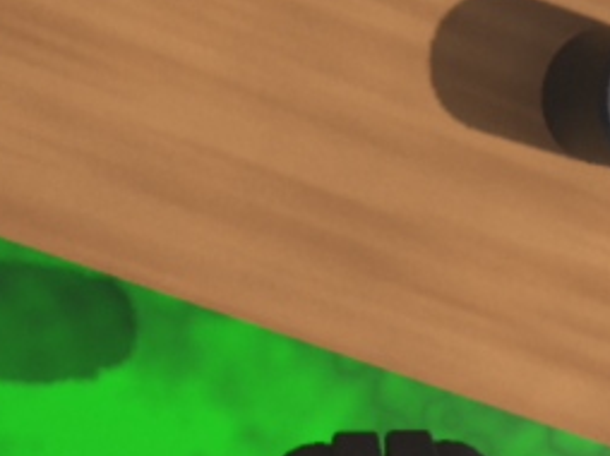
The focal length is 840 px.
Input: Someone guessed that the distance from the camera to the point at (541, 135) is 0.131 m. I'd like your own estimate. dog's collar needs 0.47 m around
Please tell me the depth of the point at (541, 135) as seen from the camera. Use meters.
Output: Around 0.158 m
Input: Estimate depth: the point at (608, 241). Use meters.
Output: Around 0.163 m
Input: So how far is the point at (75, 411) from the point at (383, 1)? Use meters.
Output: Around 0.093 m
